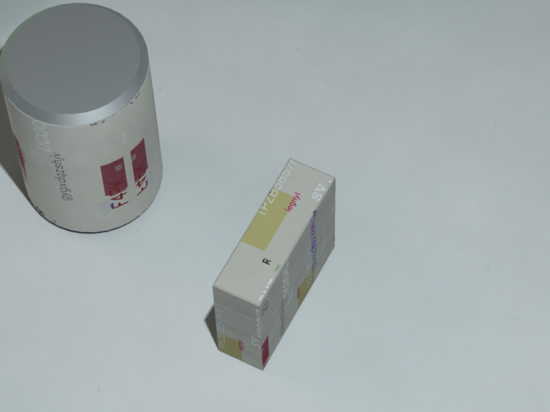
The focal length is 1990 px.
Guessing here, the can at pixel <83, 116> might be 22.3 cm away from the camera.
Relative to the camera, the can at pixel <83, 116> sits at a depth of 95.9 cm.
